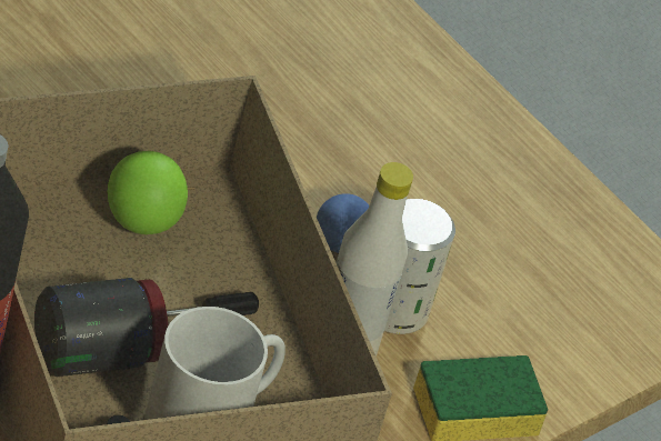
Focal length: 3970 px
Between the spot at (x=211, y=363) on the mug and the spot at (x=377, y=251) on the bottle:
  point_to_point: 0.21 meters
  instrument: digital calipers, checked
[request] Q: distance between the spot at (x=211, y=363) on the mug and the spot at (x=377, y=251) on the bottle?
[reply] The 3D distance between the spot at (x=211, y=363) on the mug and the spot at (x=377, y=251) on the bottle comes to 0.21 meters.
